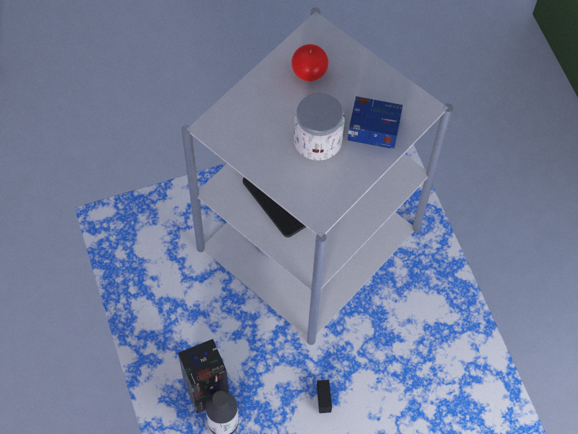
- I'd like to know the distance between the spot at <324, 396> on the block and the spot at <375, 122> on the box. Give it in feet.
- 2 ft
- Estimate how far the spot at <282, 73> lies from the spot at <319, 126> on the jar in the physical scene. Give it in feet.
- 0.7 ft
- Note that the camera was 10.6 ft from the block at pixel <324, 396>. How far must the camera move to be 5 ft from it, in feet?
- 5.6 ft
